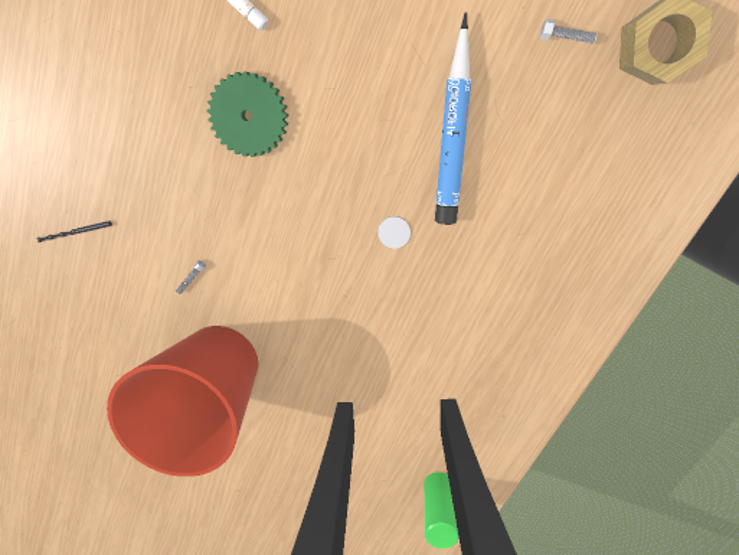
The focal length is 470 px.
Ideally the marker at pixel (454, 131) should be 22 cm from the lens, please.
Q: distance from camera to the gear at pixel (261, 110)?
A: 30.6 cm
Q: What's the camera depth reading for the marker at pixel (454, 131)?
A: 29.3 cm
